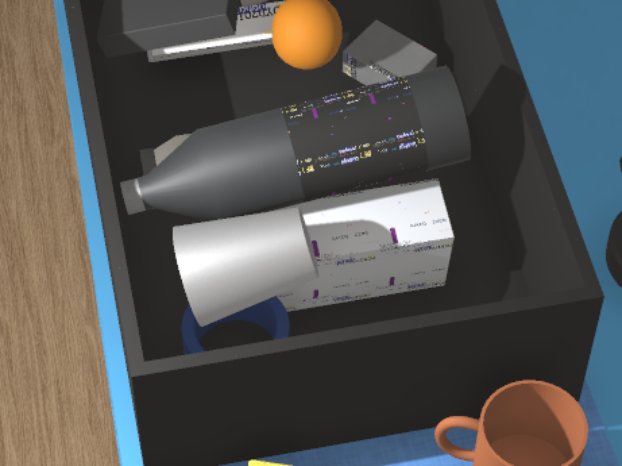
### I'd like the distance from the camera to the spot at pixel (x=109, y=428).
~7.7 ft

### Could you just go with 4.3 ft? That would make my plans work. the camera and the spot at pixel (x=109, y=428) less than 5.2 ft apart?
no

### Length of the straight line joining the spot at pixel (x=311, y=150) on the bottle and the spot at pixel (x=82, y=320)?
~3 ft

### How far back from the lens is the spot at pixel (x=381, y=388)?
~5.1 ft

